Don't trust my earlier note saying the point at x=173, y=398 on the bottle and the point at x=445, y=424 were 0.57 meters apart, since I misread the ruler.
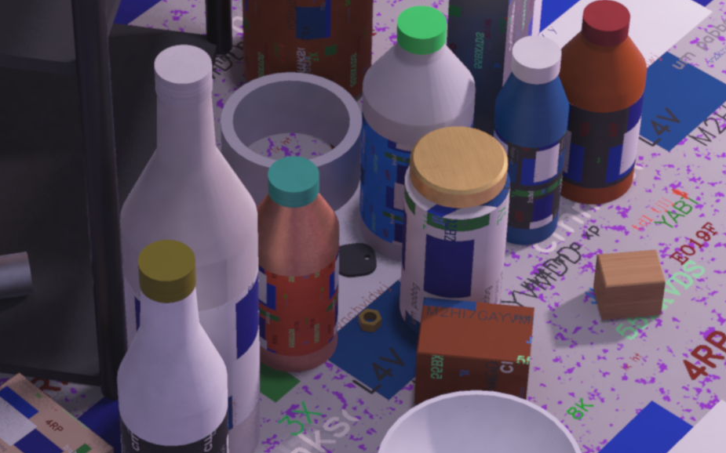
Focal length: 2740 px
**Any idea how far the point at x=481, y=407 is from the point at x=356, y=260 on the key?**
Measured point to point, the point at x=356, y=260 on the key and the point at x=481, y=407 are 0.16 meters apart.

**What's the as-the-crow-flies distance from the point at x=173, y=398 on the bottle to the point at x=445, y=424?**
A straight line from the point at x=173, y=398 on the bottle to the point at x=445, y=424 would be 0.22 meters long.

